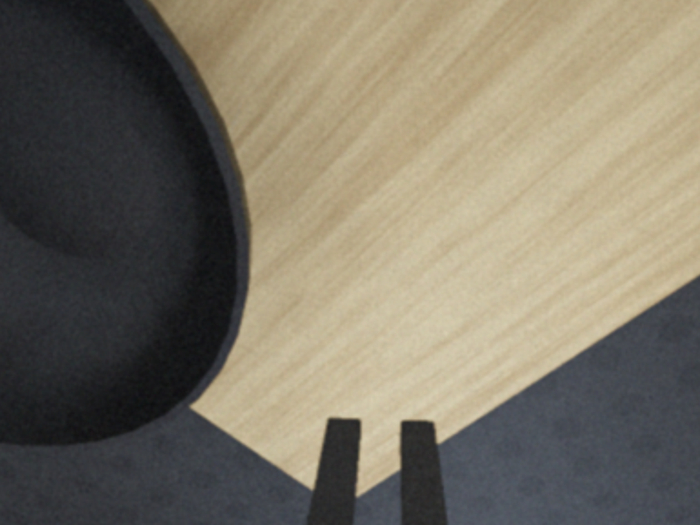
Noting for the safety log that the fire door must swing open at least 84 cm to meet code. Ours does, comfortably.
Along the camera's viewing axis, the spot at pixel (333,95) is 15.4 cm out.
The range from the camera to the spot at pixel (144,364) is 16.8 cm.
